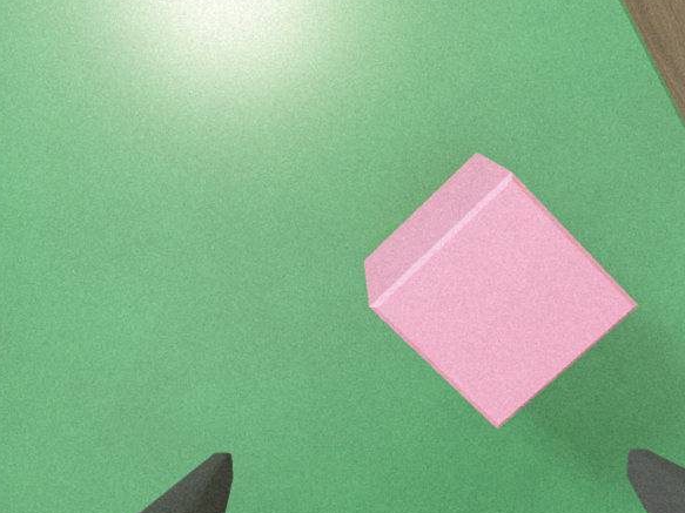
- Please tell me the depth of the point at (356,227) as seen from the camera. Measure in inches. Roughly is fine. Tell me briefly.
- The range from the camera to the point at (356,227) is 10 in.
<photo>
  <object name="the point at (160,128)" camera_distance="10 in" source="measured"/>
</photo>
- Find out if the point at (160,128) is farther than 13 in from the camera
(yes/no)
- no
